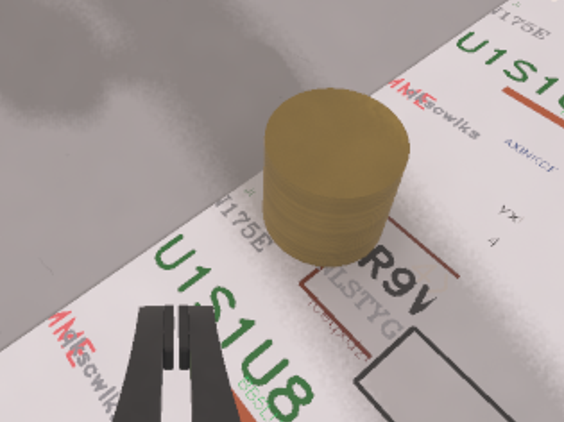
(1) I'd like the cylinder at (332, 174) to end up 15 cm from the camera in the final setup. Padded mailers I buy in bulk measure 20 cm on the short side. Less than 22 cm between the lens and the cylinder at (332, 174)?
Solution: yes
